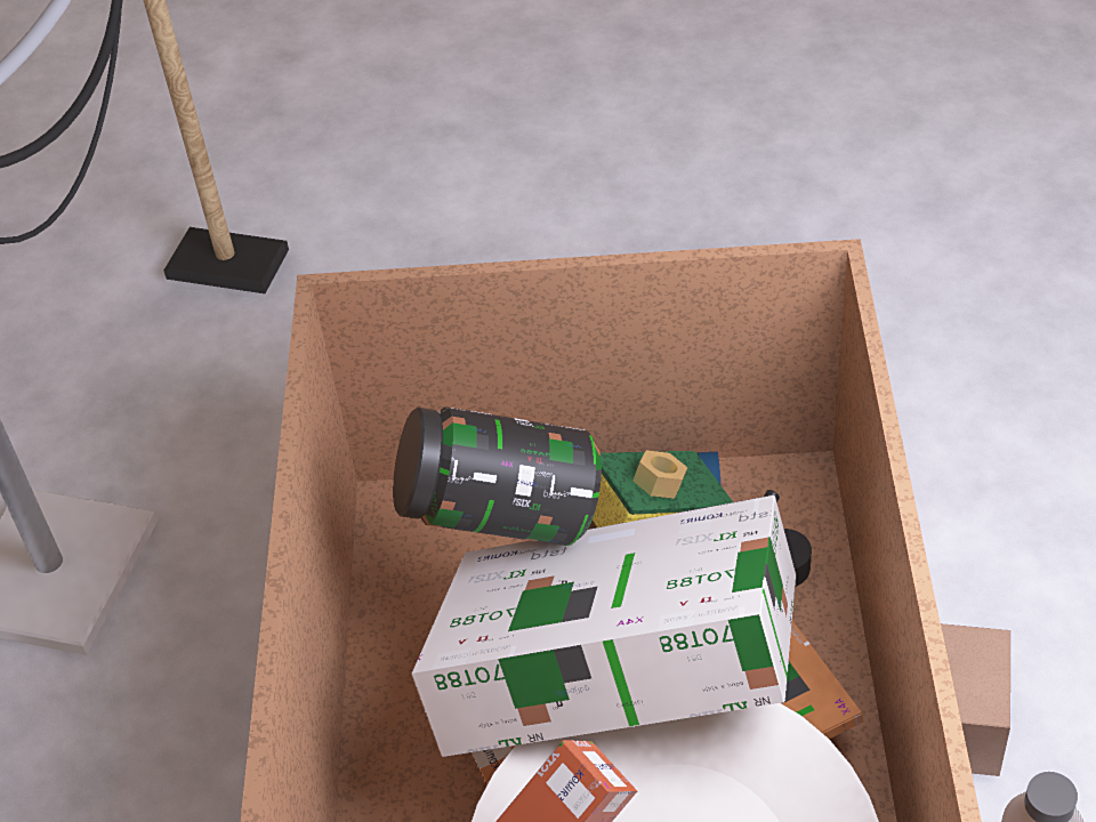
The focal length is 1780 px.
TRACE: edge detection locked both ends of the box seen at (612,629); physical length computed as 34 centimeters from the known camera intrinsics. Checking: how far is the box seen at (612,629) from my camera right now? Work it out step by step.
True span ≈ 34.0 cm, as given
Edge pixels: (414, 666), (793, 596)
Apparent span = √((793 - 414)² + (666 - 596)²) = 385 px
Distance = focal length · true span / apparent span = 1780 · 34.0 / 385 = 157.2 cm
